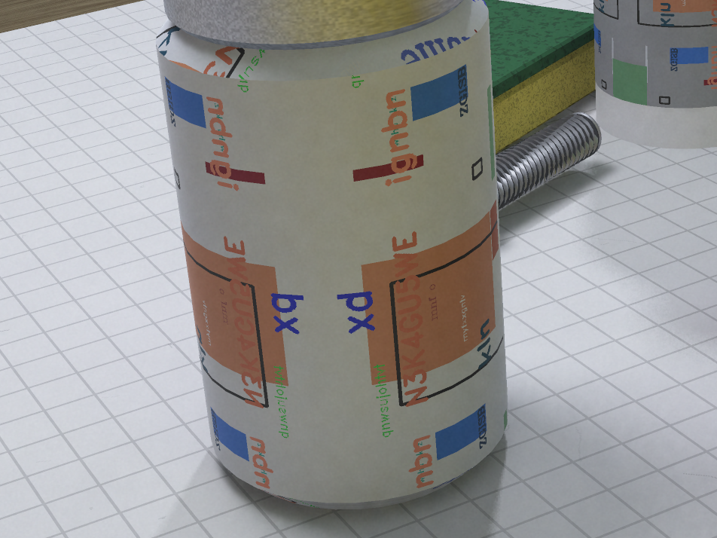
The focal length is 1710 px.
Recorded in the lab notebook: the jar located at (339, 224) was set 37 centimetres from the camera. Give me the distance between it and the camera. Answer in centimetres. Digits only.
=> 37
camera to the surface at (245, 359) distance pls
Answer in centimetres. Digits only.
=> 39
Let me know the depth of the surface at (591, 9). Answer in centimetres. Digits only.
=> 73
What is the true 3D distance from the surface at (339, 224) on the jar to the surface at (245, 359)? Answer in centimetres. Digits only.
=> 4
